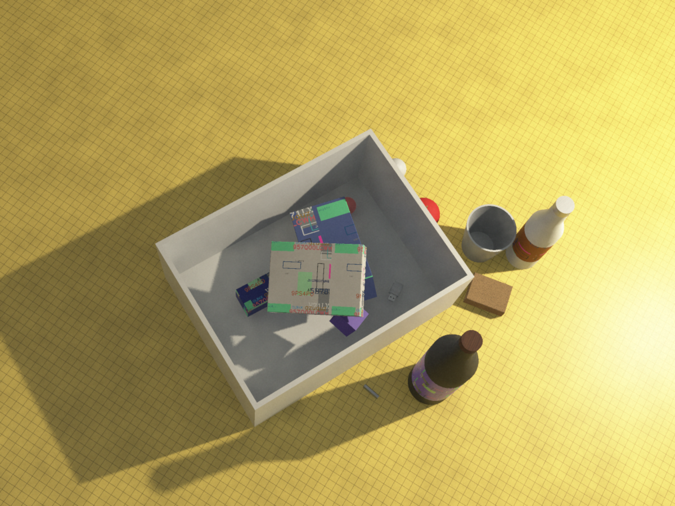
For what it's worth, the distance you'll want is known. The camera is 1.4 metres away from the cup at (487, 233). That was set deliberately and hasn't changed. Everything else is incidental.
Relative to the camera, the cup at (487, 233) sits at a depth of 1.4 metres.
